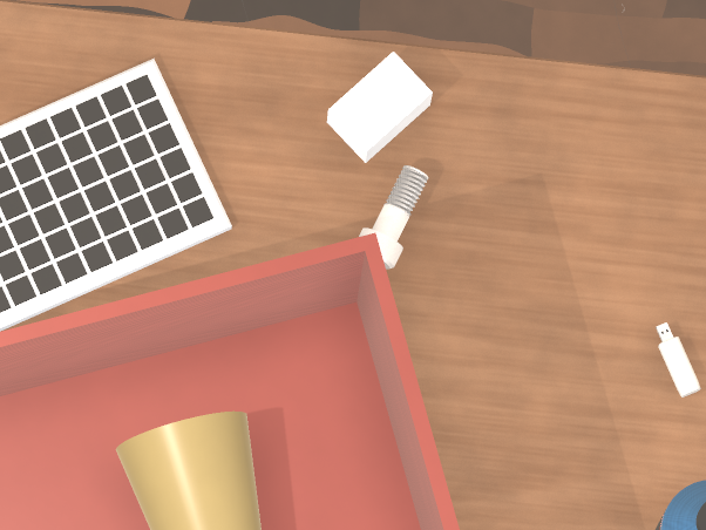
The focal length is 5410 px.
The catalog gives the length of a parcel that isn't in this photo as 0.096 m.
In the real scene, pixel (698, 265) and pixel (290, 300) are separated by 0.29 m, point to point.
